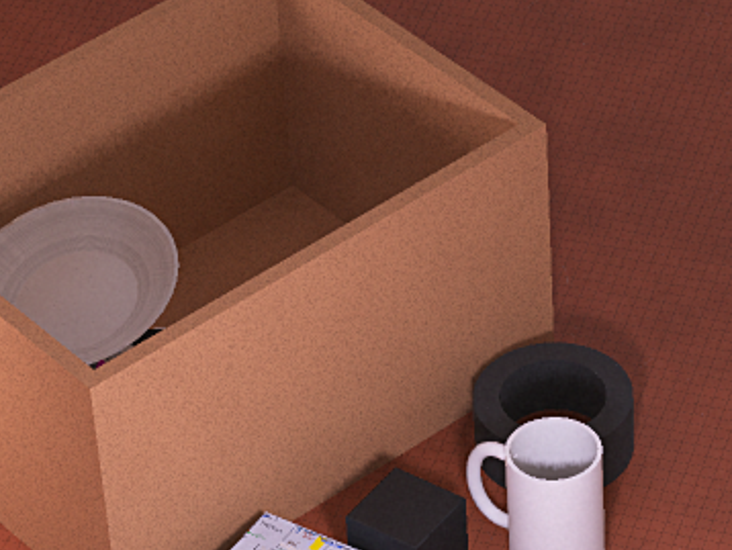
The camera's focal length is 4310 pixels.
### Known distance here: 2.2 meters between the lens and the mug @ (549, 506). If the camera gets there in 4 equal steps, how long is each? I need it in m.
0.55 m

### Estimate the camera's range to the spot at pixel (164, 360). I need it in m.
2.16 m

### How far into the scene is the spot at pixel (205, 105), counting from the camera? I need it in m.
2.43 m

